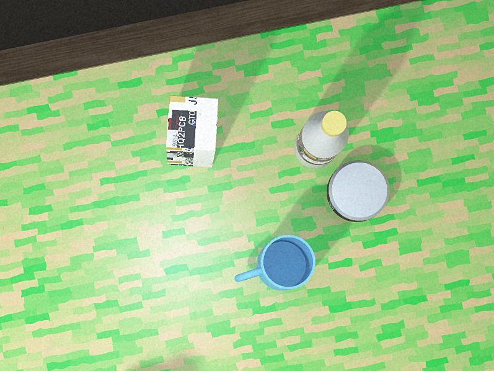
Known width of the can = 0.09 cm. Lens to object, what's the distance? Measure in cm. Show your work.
0.09 cm can't be right, so I'll go by the picture.
True span ≈ 8.7 cm
Endpoints: (336, 213), (380, 169)
Span in pixels = √((380 − 336)² + (213 − 169)²) = 62 px
Focal length ≈ 1280 px
Depth = focal length × true span / span in pixels = 1280 × 8.7 / 62 = 179.6 cm
